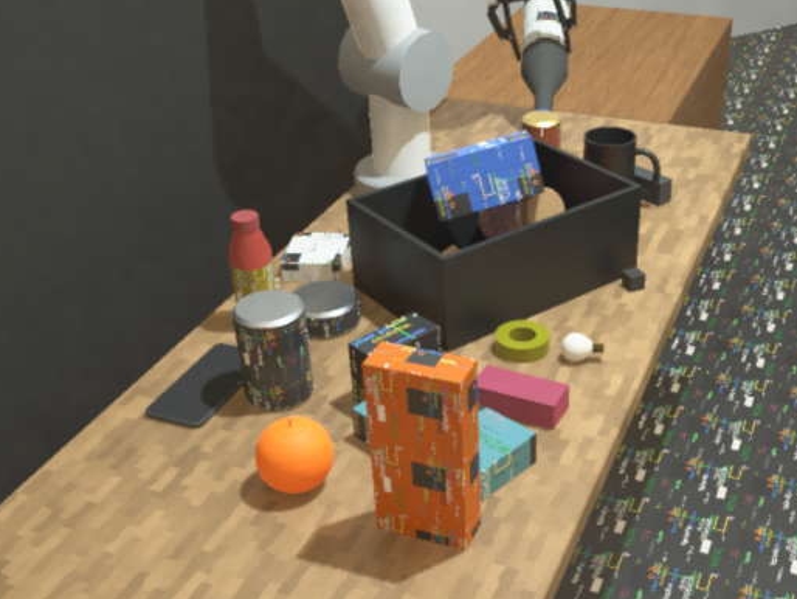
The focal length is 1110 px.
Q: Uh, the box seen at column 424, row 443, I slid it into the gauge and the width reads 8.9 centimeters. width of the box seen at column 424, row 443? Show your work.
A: Physical size ~ 8.9 cm, as given
No estimate is needed, so the answer is 8.9 cm.
